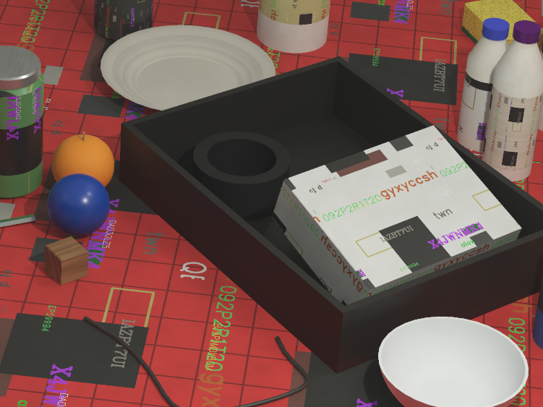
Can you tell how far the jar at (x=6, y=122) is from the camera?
Around 2.27 m.
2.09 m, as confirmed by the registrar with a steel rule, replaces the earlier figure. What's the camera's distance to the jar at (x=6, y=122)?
No need to estimate: it's 2.09 m.
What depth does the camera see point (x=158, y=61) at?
The depth is 2.39 m.
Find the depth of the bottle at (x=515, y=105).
It's 2.19 m away.
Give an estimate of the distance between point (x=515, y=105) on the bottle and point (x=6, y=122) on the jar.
Straight line: 0.52 m.
